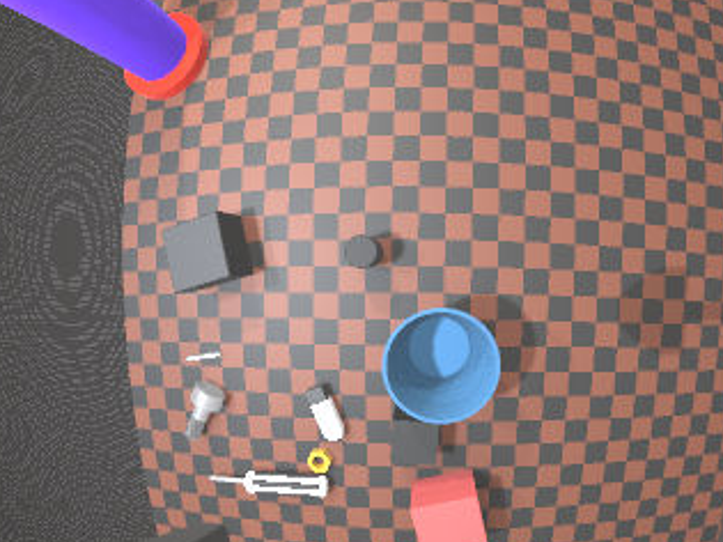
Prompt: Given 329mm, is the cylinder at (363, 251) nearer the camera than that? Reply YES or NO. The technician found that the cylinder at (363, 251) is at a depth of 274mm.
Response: YES

